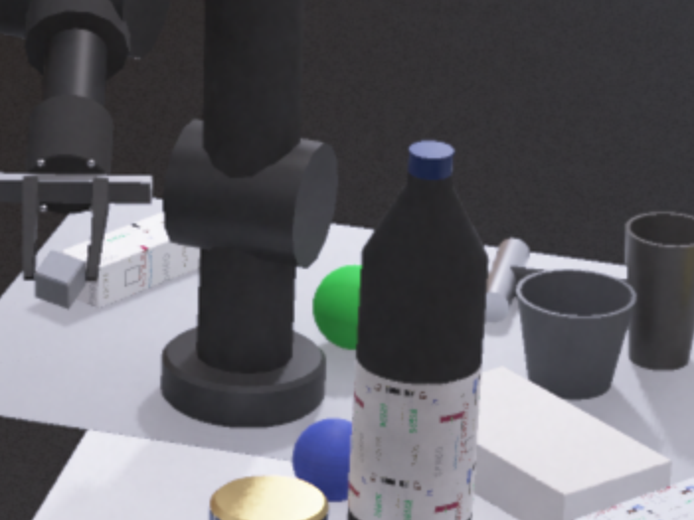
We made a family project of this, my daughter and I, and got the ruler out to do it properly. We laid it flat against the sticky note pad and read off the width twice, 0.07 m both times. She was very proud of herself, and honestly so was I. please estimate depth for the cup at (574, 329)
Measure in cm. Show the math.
Real span: about 7.6 cm
Opposite edges: (522, 334), (623, 334)
Apparent span = 623 - 522 = 101 px
Focal length: about 4480 px
Distance = focal length * real span / apparent span = 4480 * 7.6 / 101 = 337.1 cm
